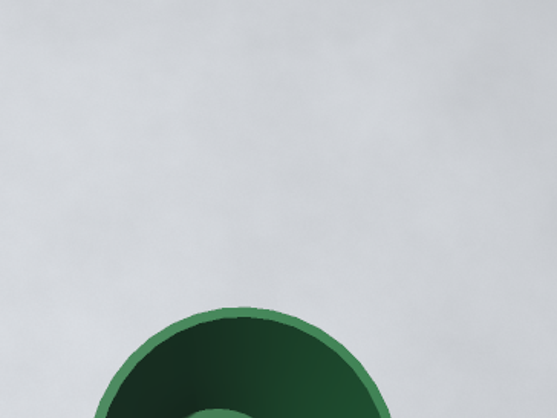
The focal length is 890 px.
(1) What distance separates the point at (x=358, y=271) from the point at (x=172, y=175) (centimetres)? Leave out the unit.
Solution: 8.7
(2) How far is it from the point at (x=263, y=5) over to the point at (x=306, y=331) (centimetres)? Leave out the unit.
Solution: 19.7
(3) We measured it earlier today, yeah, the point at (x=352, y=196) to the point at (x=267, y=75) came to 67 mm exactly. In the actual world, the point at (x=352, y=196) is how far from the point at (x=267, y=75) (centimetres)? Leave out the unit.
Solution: 6.7
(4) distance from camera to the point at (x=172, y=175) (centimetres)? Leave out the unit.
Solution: 36.9
